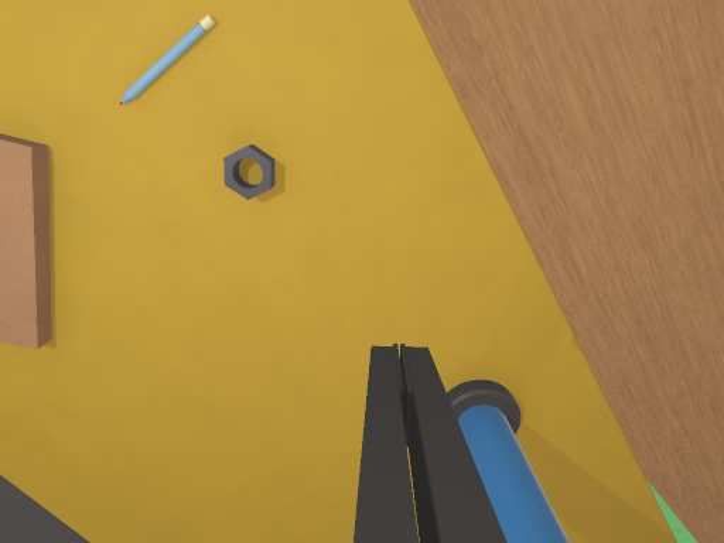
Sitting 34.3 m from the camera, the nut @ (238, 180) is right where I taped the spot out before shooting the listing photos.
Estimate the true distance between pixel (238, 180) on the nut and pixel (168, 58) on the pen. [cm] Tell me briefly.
About 10.3cm apart.
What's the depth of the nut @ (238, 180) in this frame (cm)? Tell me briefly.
About 34.3cm, going by the photo. Is 34.3 m a typo?
